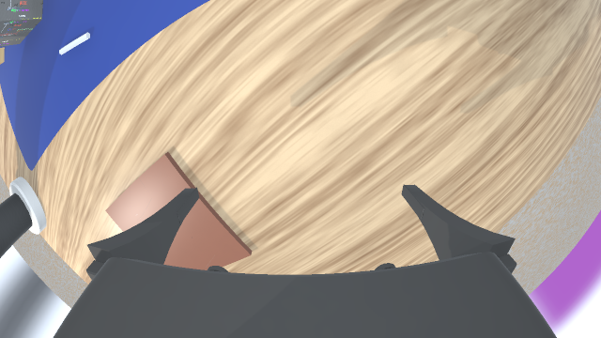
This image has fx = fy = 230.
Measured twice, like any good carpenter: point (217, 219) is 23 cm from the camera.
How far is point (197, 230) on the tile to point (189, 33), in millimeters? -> 201
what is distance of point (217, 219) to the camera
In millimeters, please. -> 230
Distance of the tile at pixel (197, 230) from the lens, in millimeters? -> 236
